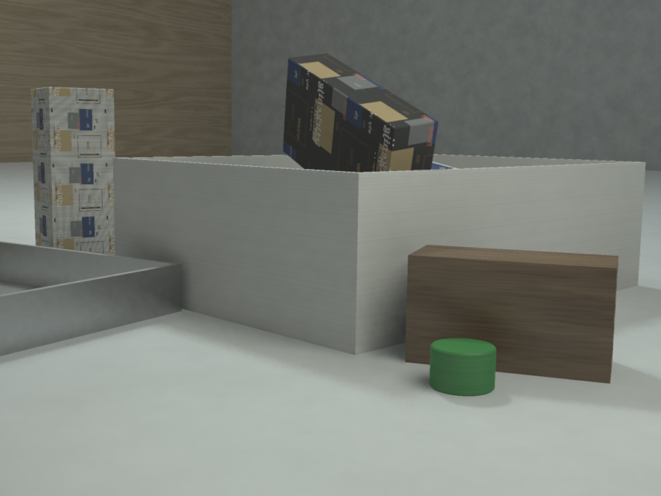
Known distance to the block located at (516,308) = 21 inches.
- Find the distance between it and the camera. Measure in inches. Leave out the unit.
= 21
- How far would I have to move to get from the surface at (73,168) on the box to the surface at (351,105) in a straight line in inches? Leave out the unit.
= 16
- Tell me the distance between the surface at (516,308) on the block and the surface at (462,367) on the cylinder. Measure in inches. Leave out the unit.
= 3
